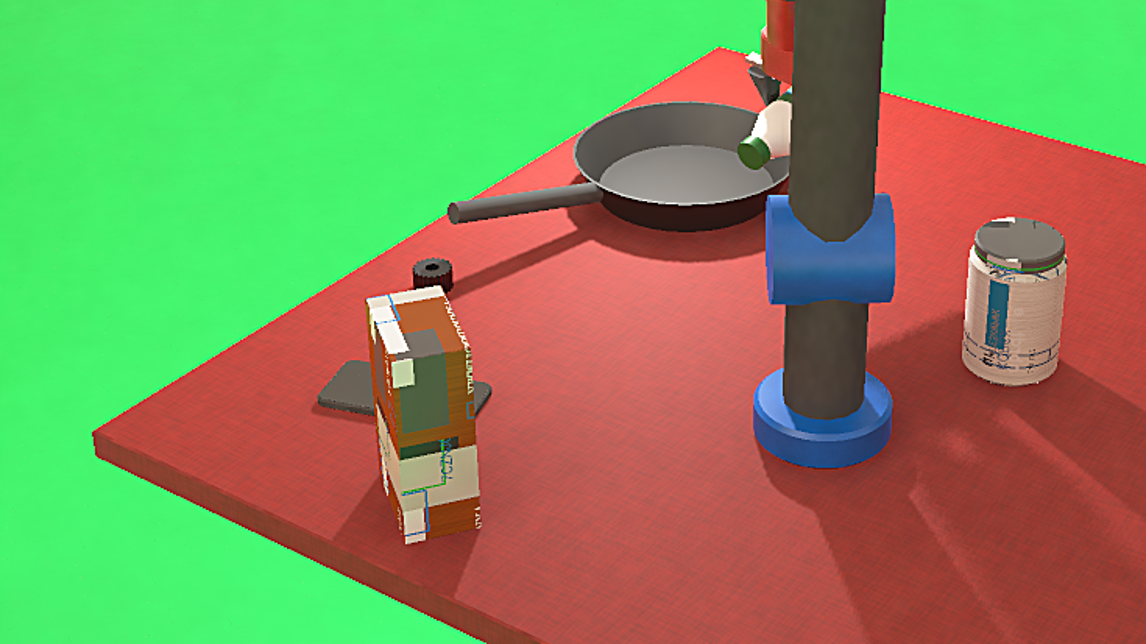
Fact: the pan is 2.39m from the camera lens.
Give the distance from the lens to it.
2.39m
